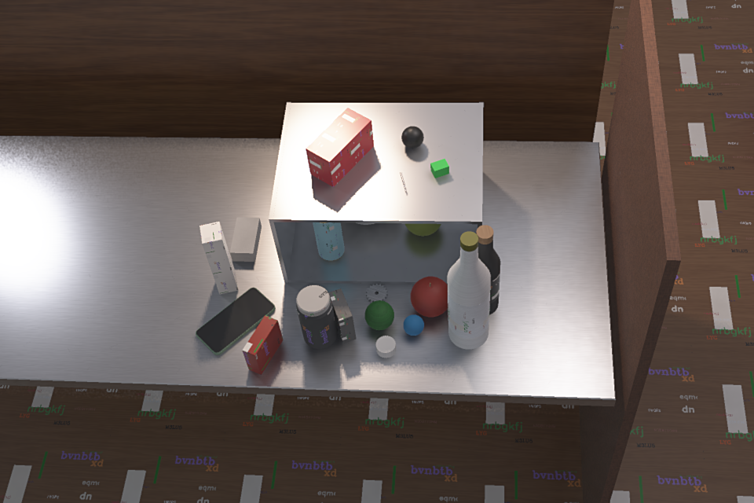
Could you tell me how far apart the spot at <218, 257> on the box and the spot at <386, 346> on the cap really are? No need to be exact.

approx. 36 centimeters

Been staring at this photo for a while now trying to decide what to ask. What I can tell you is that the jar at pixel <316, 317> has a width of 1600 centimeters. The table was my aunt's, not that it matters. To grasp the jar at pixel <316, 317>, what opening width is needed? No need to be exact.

About 6 centimeters, going by the photo. Is 1600 centimeters a typo?

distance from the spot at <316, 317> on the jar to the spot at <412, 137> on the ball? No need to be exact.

approx. 38 centimeters

